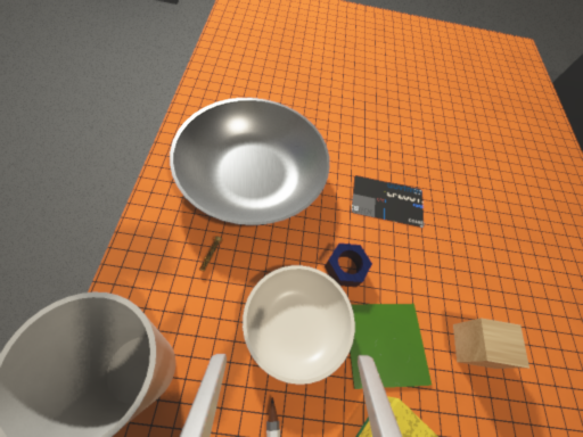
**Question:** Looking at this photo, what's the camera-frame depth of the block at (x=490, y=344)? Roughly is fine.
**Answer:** 25cm

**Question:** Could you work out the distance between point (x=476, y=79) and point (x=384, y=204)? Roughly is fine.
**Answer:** 32cm

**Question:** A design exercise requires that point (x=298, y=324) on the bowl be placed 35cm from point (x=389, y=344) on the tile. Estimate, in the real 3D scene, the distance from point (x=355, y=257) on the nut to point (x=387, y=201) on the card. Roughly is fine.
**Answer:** 9cm

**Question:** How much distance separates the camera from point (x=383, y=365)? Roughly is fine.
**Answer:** 27cm

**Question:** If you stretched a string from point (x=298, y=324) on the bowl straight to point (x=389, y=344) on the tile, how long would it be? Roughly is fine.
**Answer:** 9cm

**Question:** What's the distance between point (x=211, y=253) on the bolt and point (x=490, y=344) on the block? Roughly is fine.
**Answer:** 26cm

